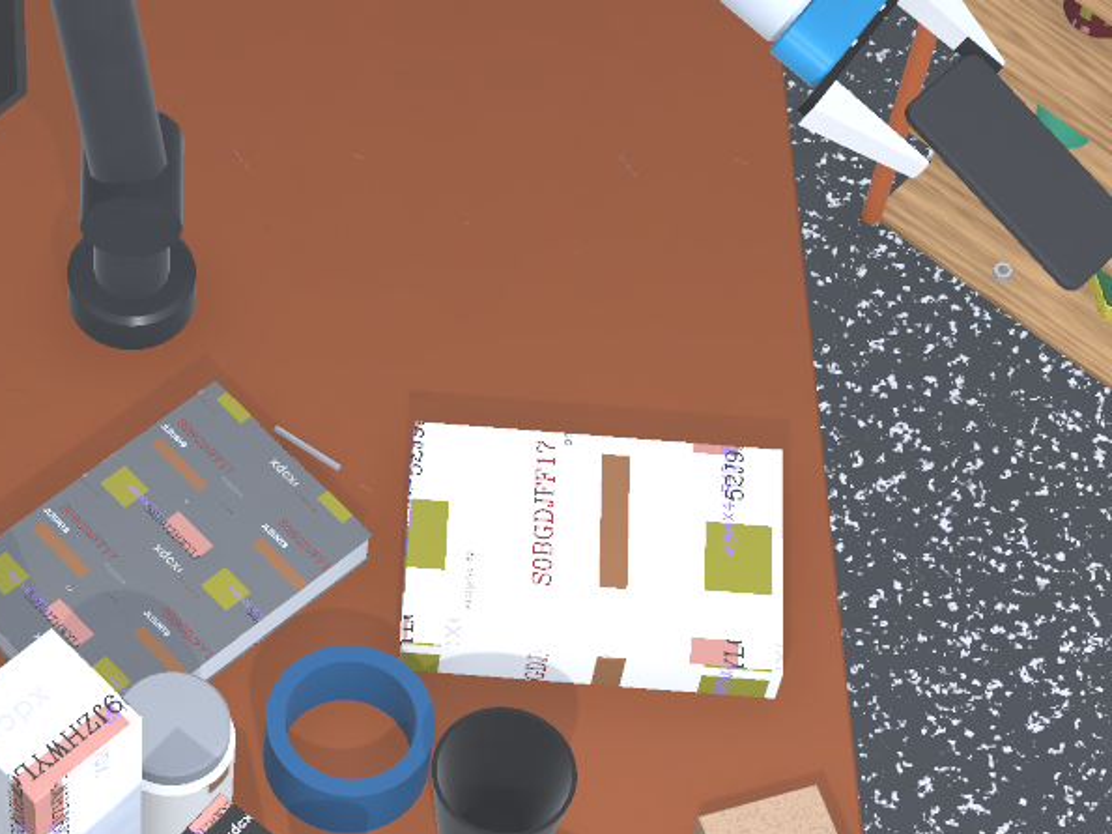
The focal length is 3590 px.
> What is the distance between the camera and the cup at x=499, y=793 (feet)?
6.8 ft.
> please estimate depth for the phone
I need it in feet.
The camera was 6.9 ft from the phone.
6.9 ft.
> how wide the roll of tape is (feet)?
0.3 ft.
